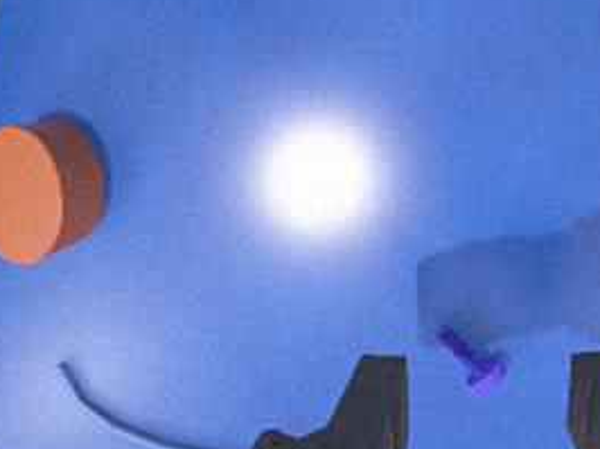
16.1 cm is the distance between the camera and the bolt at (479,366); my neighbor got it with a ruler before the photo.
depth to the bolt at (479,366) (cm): 16.1
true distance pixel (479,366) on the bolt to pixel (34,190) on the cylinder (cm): 14.7
